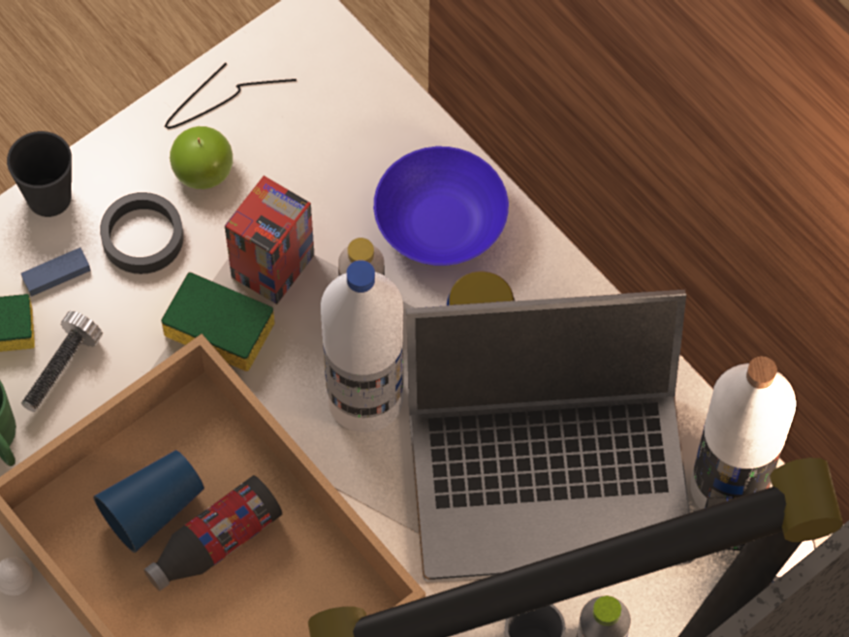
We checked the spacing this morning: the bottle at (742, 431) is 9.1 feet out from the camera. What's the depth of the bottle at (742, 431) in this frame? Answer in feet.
9.1 feet
